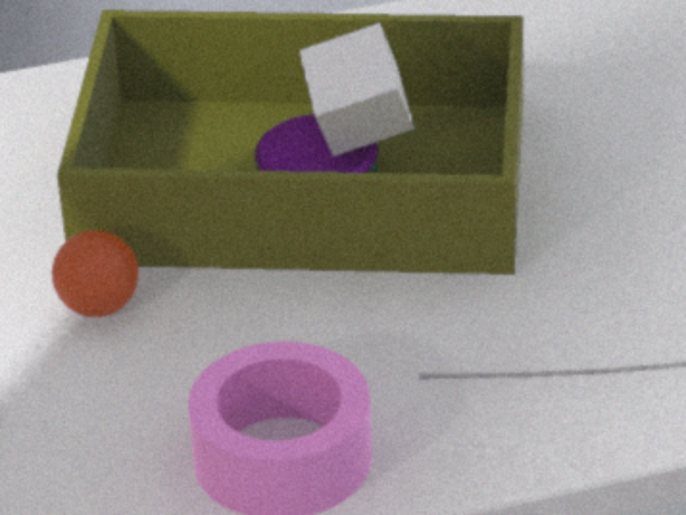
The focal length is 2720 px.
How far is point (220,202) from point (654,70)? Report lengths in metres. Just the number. 0.38
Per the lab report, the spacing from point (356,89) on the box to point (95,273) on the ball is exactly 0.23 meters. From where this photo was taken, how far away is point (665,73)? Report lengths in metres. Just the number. 2.05
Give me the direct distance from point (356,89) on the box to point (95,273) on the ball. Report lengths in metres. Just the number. 0.23
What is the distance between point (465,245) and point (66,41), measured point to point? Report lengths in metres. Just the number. 1.82
